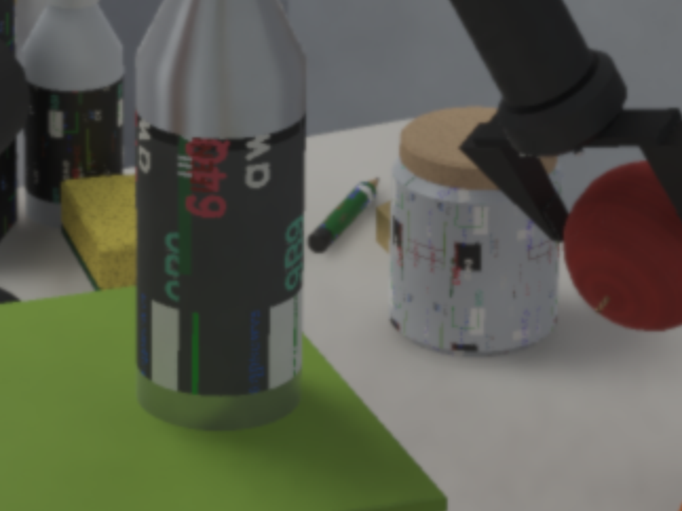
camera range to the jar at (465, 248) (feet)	7
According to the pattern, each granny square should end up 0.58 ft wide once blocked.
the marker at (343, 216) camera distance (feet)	7
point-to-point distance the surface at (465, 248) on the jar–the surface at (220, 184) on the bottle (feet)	2
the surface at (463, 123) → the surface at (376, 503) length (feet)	2
